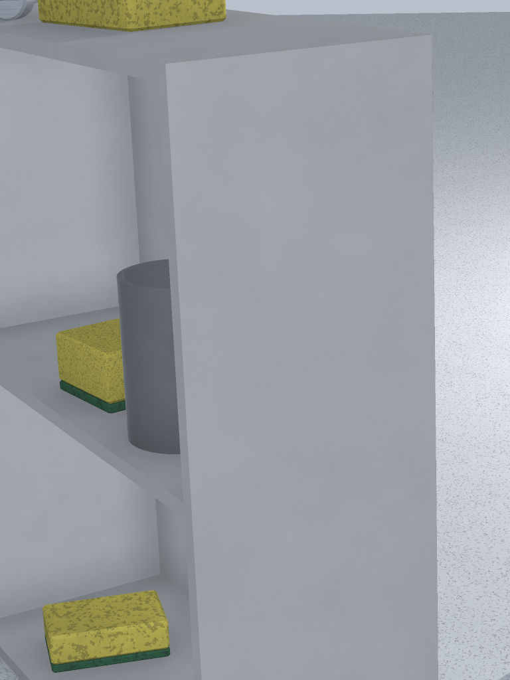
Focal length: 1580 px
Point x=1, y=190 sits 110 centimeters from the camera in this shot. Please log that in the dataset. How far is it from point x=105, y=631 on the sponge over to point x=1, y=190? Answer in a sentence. A straight line from point x=105, y=631 on the sponge to point x=1, y=190 would be 31.5 centimeters long.
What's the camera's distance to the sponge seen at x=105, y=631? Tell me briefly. The depth at the sponge seen at x=105, y=631 is 109.5 centimeters.
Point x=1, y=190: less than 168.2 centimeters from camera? yes
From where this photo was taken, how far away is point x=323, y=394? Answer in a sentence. Relative to the camera, point x=323, y=394 sits at a depth of 81.8 centimeters.
